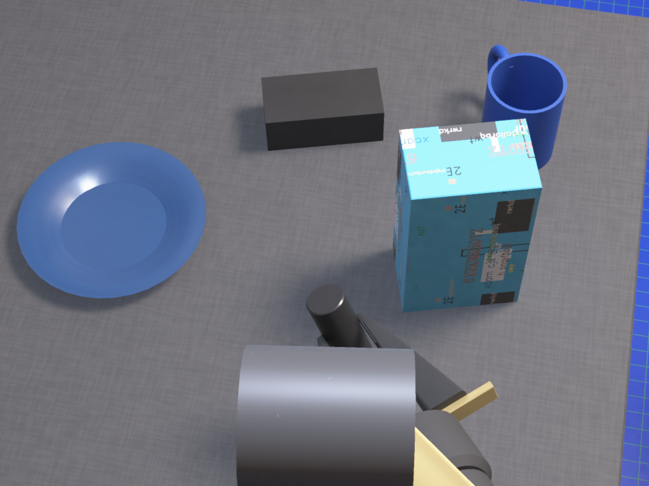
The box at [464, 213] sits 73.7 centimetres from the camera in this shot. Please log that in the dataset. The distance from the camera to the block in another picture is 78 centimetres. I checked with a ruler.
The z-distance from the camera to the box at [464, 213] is 73.7 centimetres.
